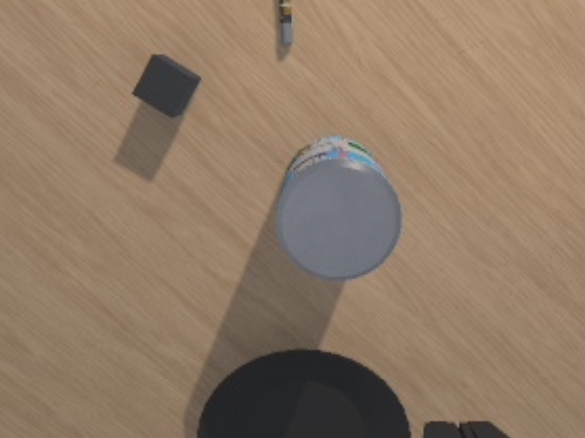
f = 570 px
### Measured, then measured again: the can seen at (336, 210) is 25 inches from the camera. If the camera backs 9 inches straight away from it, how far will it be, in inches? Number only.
34

